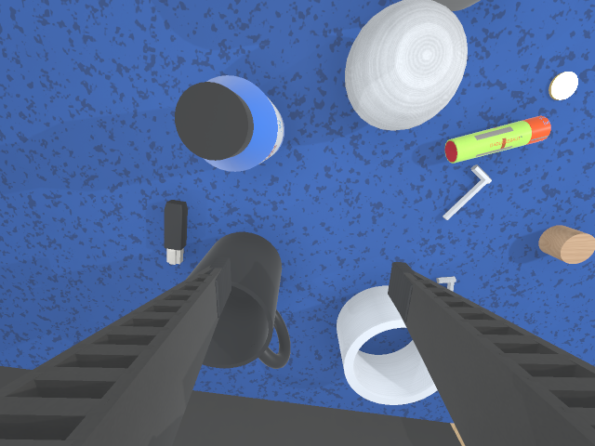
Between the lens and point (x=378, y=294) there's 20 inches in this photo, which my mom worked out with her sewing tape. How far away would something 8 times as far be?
160 inches
